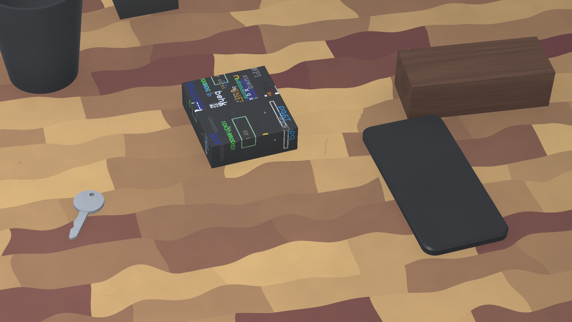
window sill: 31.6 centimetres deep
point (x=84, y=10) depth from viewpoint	123.3 centimetres
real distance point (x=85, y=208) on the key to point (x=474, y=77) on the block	34 centimetres
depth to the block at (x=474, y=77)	111.4 centimetres
